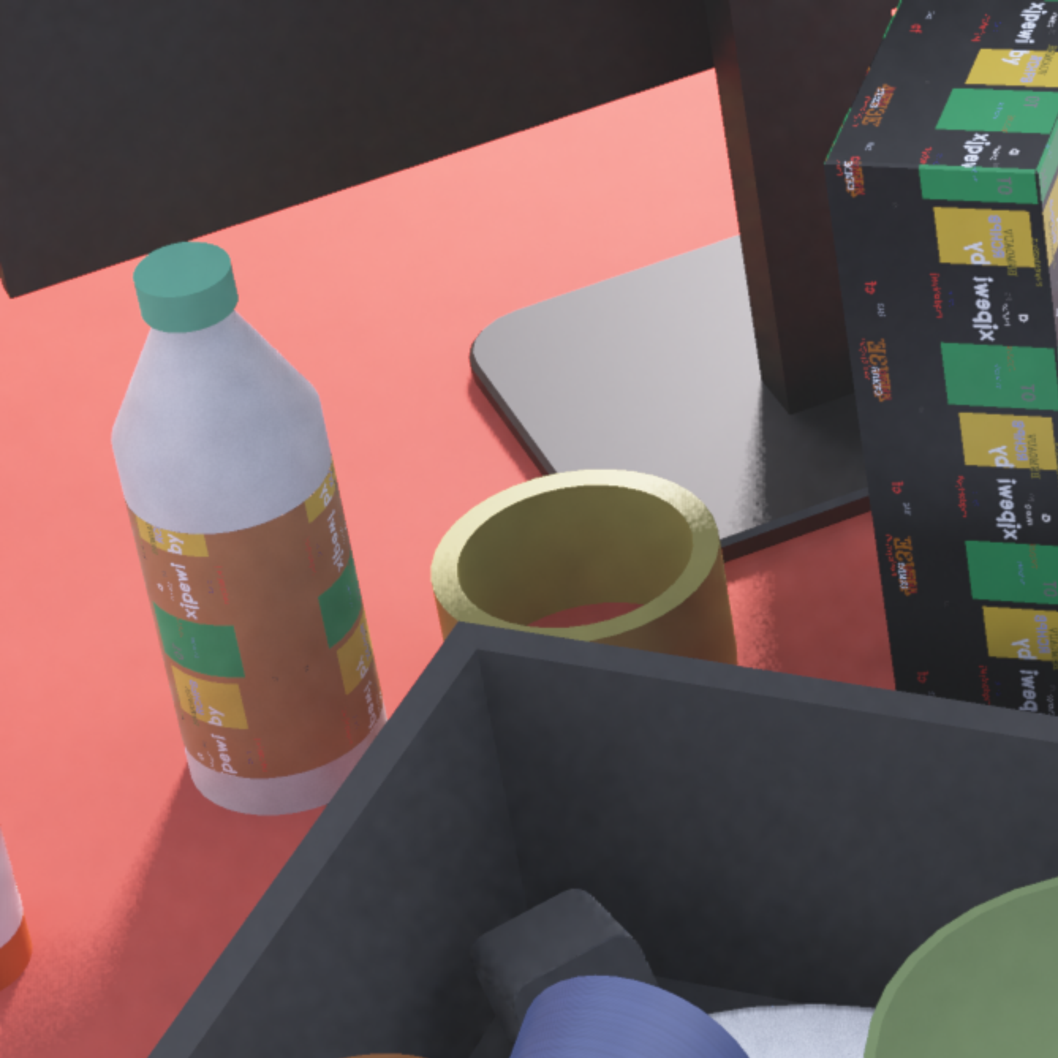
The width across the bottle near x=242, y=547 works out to 6cm.
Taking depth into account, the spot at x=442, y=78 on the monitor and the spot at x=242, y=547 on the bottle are 19cm apart.
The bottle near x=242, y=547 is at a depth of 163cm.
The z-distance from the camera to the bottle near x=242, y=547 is 163cm.
